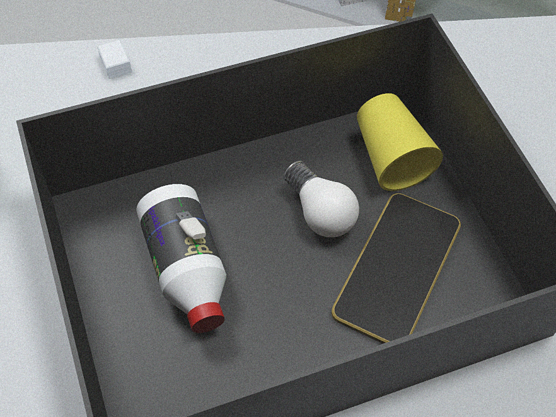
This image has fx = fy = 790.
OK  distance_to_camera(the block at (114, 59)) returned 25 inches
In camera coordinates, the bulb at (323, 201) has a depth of 21 inches.
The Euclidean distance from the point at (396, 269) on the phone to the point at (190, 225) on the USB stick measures 6 inches.
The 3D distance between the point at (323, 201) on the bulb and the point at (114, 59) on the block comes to 9 inches.
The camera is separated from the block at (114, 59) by 25 inches.
